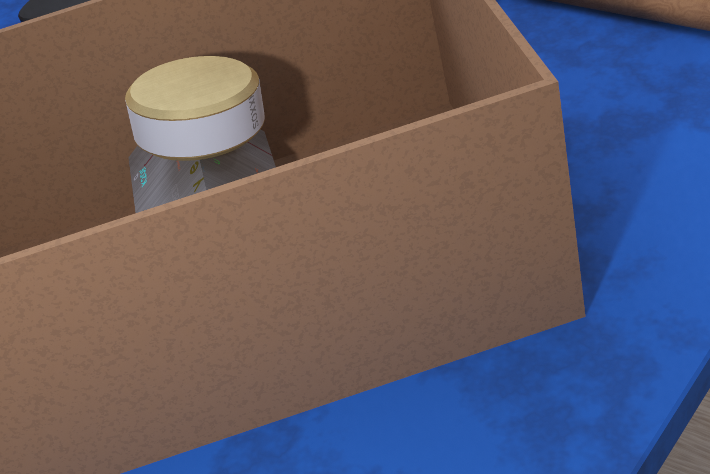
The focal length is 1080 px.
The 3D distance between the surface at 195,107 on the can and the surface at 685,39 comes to 410 mm.
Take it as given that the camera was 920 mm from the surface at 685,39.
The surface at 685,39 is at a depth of 920 mm.
